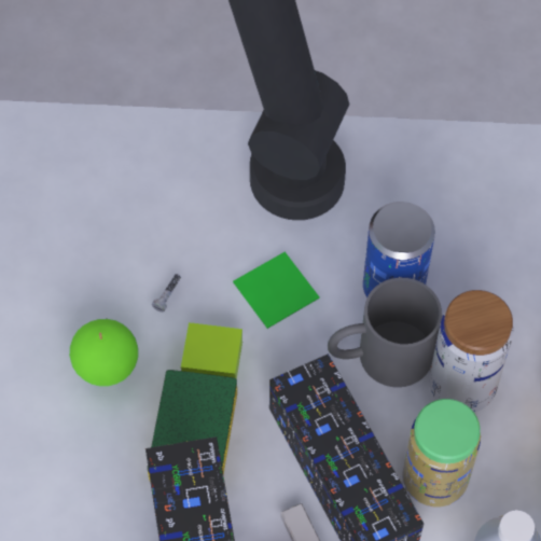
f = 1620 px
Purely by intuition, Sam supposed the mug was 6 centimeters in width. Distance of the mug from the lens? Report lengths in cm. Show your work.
Real span ~ 8.4 cm
Edges: (364, 311), (434, 352)
Span in the image = sqrt((434 - 364)**2 + (352 - 311)**2) = 81 px
Depth = focal length * real span / span in the image = 1620 * 8.4 / 81 = 168.0 cm
